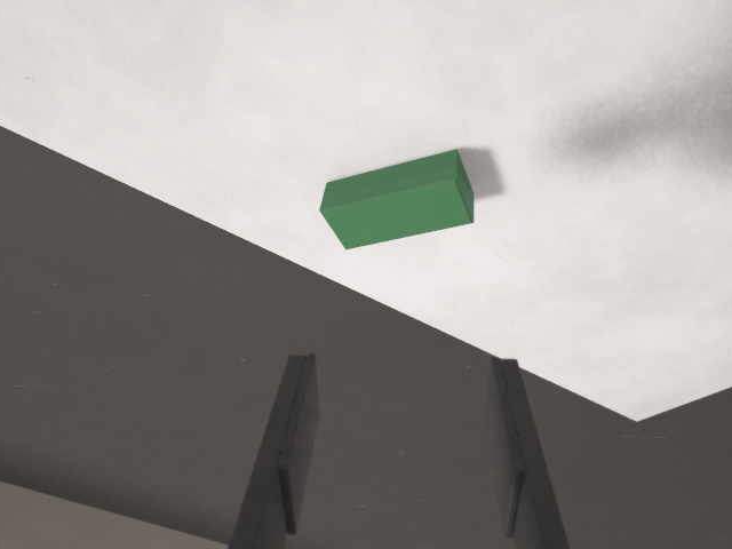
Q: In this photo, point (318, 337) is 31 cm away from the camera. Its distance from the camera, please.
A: 31 cm
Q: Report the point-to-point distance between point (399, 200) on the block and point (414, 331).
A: 11.3 cm
